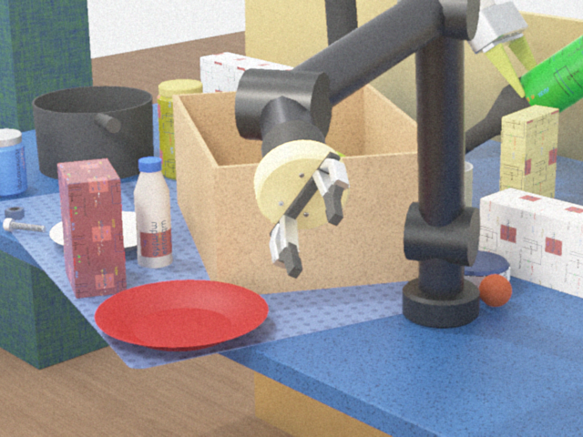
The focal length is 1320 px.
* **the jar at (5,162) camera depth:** 6.7 feet.
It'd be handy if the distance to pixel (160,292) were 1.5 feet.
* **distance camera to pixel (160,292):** 5.3 feet.
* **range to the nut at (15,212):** 6.4 feet.
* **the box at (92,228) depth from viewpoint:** 5.3 feet.
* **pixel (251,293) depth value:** 5.2 feet.
